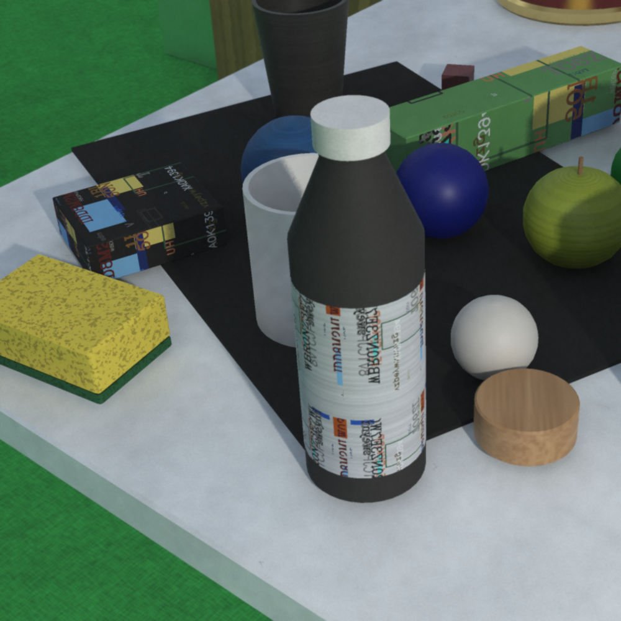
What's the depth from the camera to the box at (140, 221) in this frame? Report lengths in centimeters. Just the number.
67.9
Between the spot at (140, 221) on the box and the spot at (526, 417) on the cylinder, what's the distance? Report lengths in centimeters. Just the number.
27.2
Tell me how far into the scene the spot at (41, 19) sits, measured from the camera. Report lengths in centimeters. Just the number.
334
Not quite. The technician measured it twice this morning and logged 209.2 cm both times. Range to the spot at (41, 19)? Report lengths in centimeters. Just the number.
209.2
